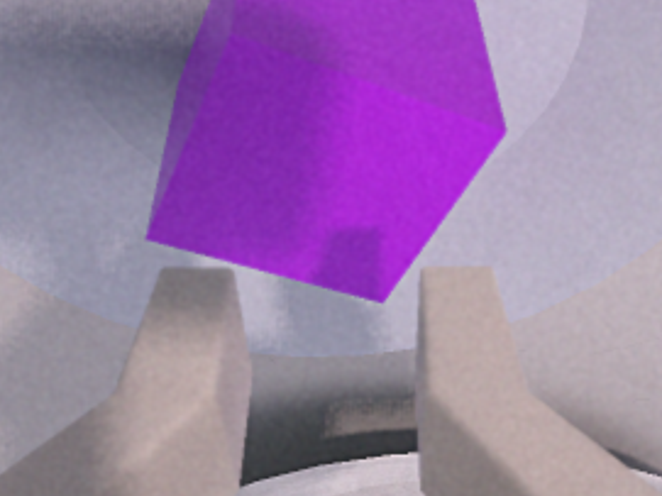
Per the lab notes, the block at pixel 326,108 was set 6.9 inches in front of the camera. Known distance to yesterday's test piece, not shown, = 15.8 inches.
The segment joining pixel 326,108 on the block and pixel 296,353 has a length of 5.9 inches.
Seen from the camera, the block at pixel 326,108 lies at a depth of 6.9 inches.
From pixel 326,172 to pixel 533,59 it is 3.4 inches.
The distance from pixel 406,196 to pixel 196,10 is 3.2 inches.
